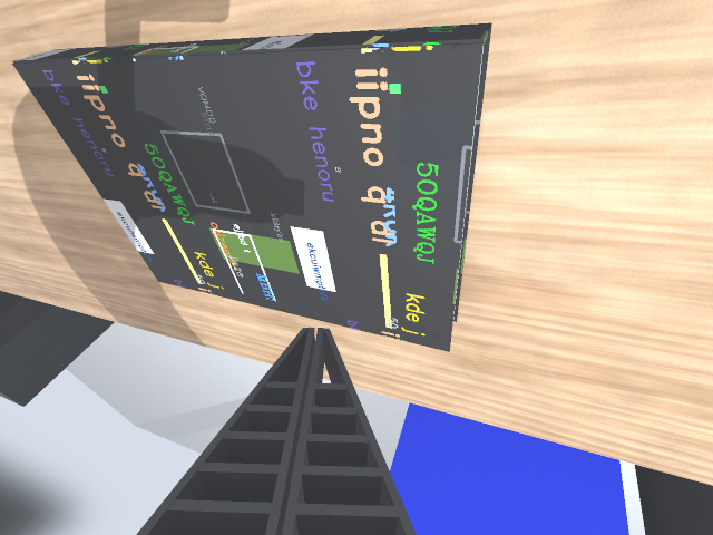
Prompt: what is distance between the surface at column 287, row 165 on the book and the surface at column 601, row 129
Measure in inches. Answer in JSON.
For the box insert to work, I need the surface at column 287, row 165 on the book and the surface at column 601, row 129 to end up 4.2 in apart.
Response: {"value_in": 5}

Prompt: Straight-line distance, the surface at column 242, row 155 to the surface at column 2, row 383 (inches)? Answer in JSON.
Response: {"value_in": 93.8}

